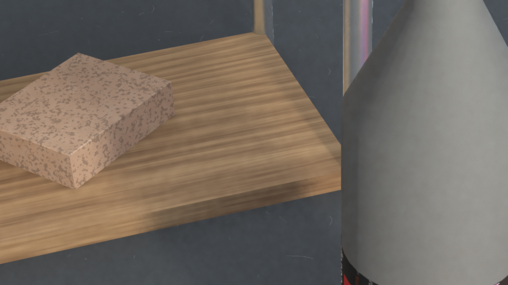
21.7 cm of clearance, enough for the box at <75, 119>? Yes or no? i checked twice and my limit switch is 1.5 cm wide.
yes

